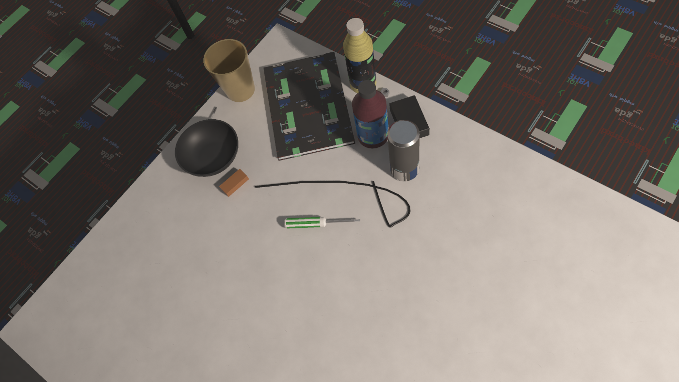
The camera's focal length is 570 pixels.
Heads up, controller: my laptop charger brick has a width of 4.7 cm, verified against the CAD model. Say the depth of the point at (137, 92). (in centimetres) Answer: 199.4 centimetres
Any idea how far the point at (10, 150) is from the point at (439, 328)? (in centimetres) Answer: 168.1 centimetres
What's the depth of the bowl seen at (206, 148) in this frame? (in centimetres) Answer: 113.3 centimetres
